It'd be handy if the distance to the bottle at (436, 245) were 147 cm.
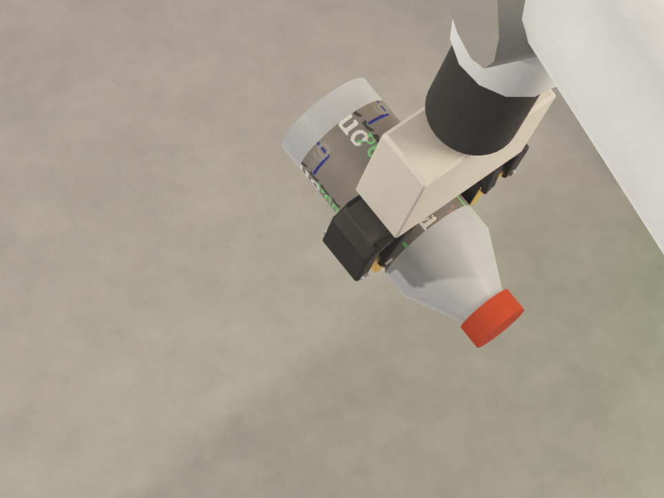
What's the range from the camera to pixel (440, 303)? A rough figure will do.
118 cm
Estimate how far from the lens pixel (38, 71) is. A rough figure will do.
279 cm
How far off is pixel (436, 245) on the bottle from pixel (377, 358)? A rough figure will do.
131 cm
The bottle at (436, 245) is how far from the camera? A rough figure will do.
117 cm
